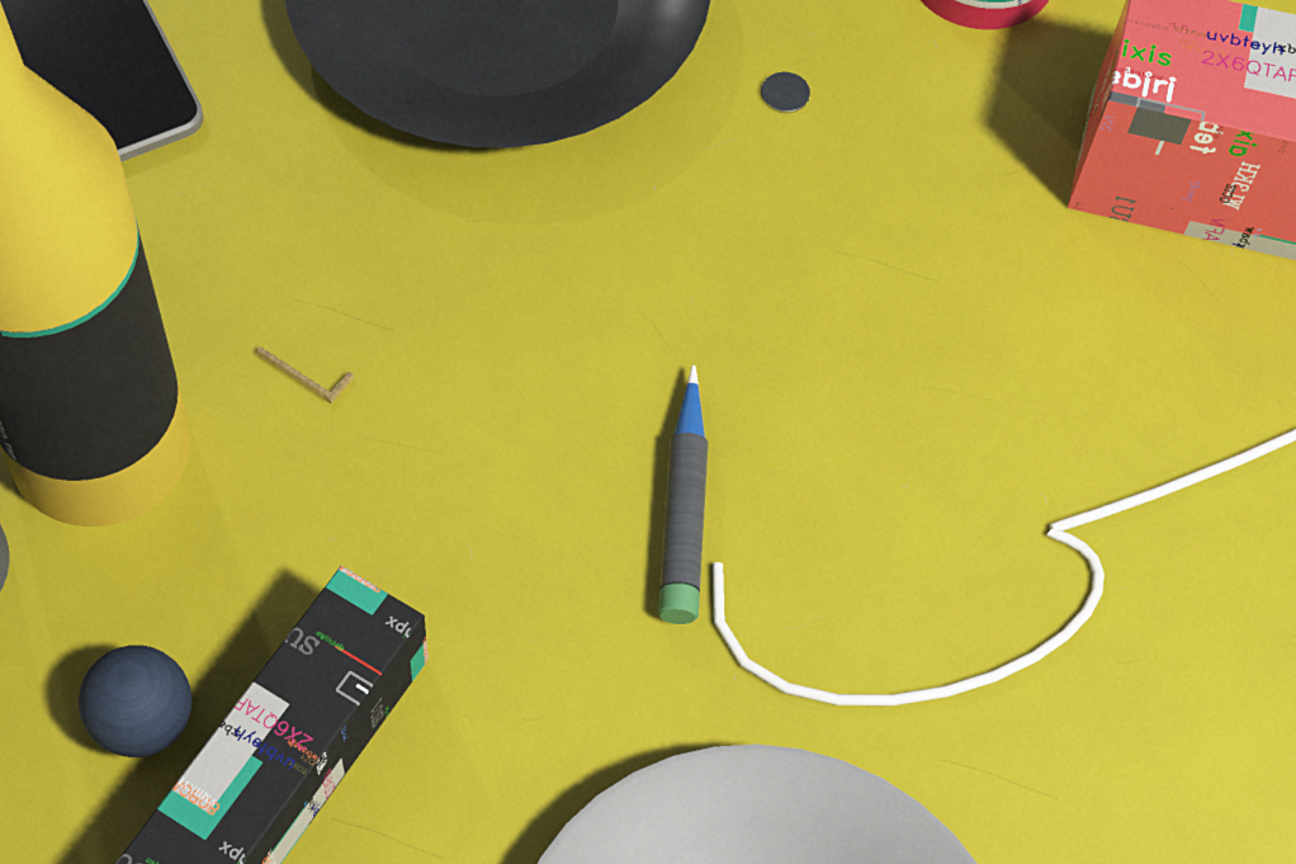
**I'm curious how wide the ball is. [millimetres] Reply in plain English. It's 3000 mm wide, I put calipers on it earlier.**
That 3000 mm doesn't fit this picture. I'd estimate 42 mm.

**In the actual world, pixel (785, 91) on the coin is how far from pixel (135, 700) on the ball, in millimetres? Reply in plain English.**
About 411 mm apart.

